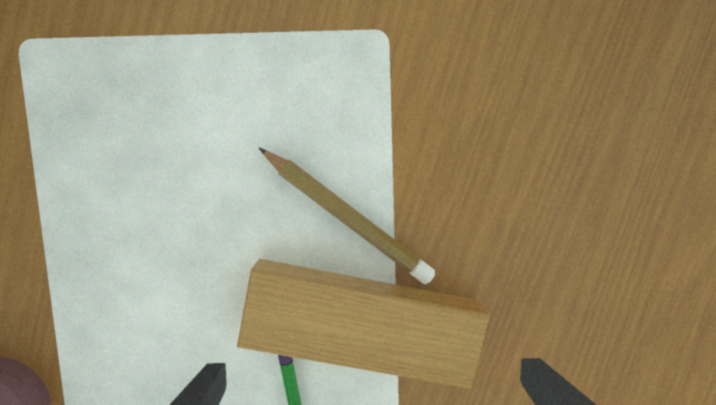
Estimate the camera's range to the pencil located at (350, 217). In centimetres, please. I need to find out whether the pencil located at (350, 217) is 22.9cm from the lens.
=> approximately 24cm
